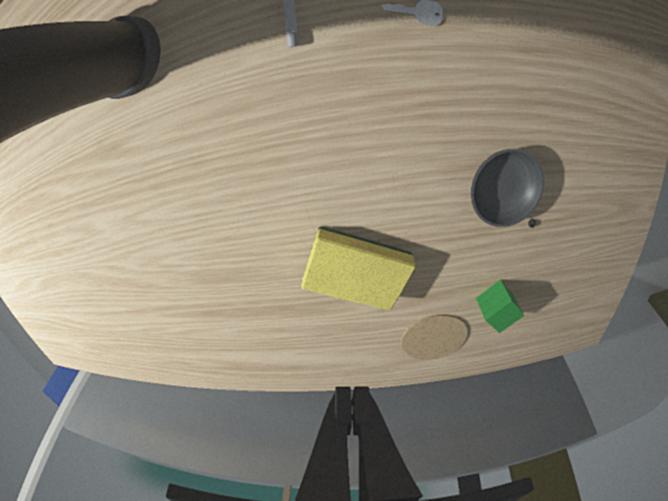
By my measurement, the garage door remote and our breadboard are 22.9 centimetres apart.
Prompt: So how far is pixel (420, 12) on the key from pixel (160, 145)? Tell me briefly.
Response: Around 28.9 centimetres, point to point.

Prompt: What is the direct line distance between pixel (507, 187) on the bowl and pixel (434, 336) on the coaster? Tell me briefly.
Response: Somewhere around 23.5 centimetres.

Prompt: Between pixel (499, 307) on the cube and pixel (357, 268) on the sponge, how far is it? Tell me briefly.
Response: It comes to 18.5 centimetres.

